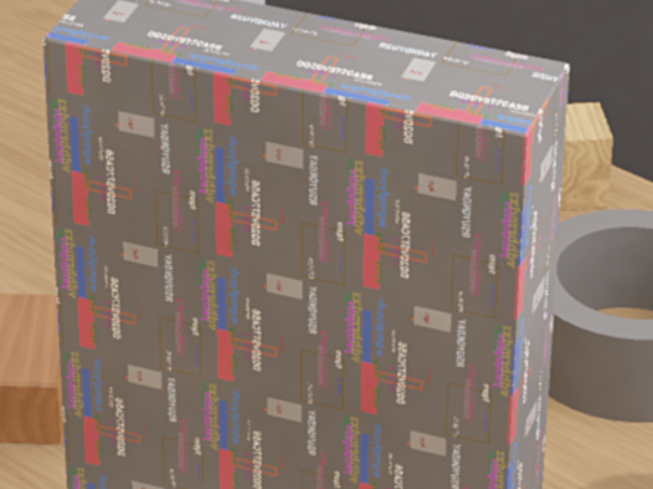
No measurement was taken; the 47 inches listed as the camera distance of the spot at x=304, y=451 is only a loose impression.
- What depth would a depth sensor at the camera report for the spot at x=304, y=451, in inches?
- 44 inches
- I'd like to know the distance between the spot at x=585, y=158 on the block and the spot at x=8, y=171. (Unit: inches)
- 12 inches
